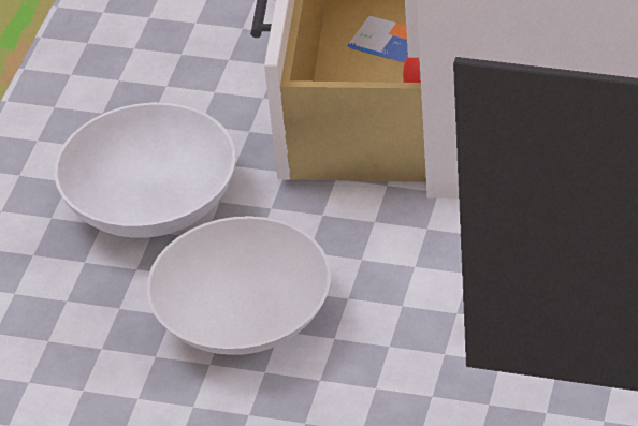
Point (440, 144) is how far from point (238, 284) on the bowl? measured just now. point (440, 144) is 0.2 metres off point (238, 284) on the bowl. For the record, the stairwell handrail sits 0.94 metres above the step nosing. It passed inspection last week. 0.2 metres
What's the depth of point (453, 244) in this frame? about 1.88 metres
